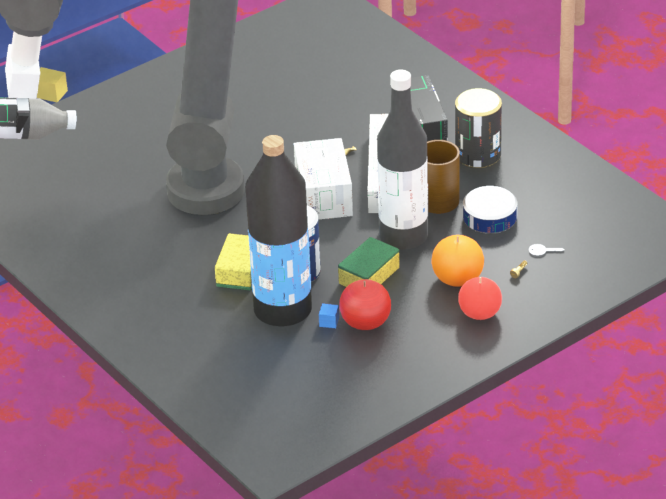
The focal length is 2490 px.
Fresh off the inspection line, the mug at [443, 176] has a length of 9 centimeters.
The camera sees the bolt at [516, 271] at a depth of 300 centimeters.
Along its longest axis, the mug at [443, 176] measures 9 centimeters.
